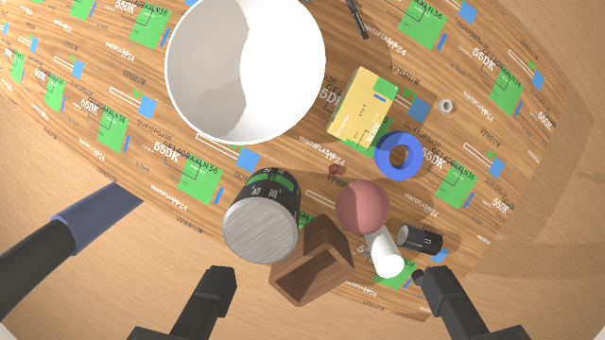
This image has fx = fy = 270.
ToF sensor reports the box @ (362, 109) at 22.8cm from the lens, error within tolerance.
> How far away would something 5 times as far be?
Going by the figure you gave, it's 114cm.
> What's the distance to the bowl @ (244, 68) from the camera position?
The bowl @ (244, 68) has a depth from the camera of 25.3cm.
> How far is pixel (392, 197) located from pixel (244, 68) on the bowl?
Measured point to point, pixel (244, 68) on the bowl and pixel (392, 197) are 20.8cm apart.
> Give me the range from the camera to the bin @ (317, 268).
The camera is separated from the bin @ (317, 268) by 29.3cm.
